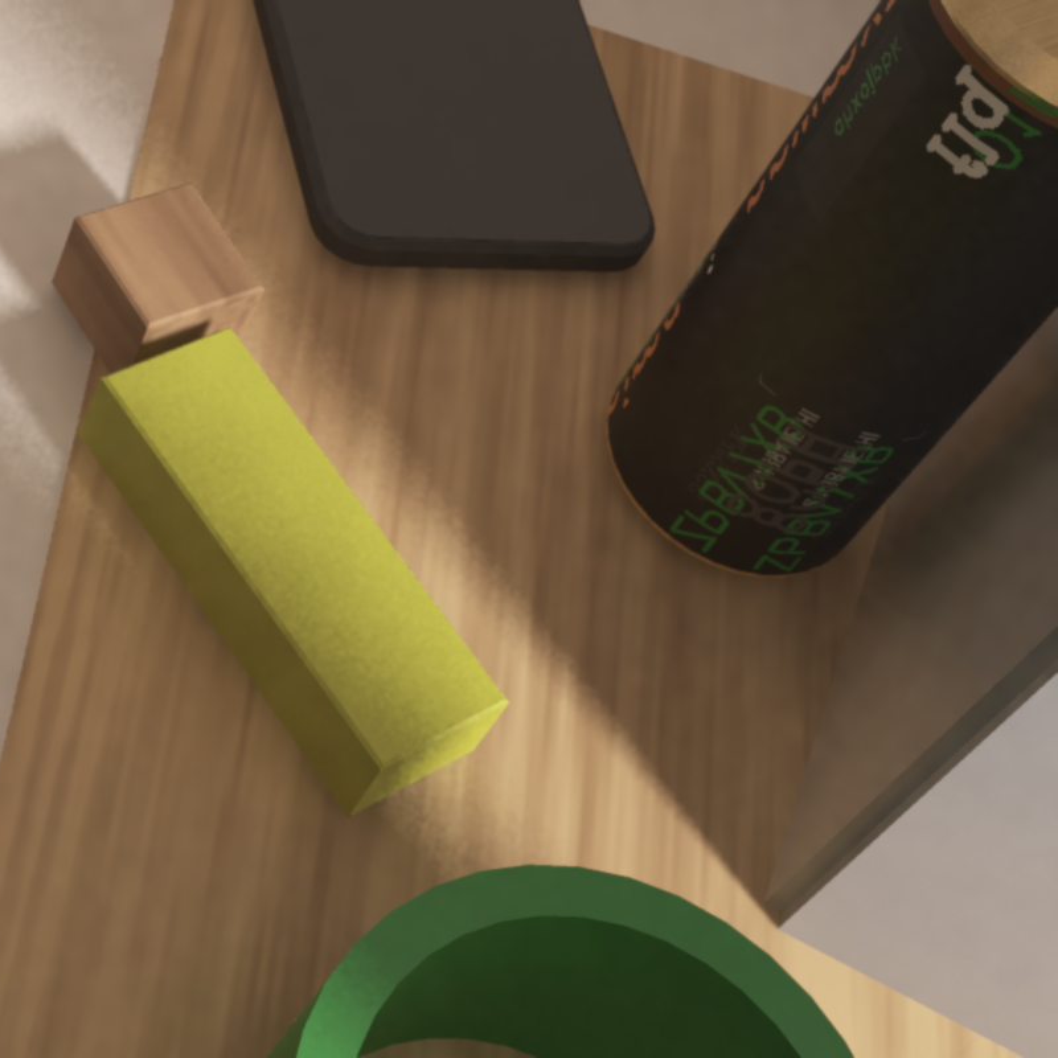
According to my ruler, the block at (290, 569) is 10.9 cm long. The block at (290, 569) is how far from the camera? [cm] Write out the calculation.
True size ~ 10.9 cm (from the question)
Edges: (147, 360), (435, 769)
Size in pixels = sqrt((435 - 147)**2 + (769 - 360)**2) = 500 px
Focal length ~ 2560 px
Depth = focal length * true size / size in pixels = 2560 * 10.9 / 500 = 55.8 cm
